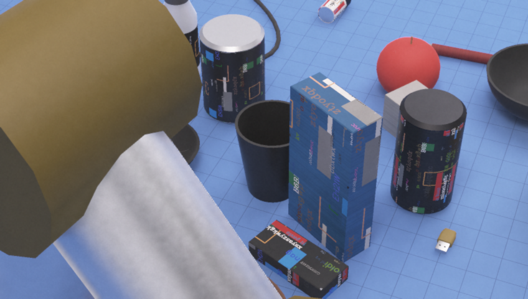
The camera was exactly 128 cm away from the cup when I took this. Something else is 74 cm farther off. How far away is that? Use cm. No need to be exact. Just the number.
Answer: 202
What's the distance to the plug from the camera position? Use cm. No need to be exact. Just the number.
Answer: 128
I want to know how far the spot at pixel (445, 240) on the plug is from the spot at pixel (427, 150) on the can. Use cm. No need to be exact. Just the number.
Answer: 13
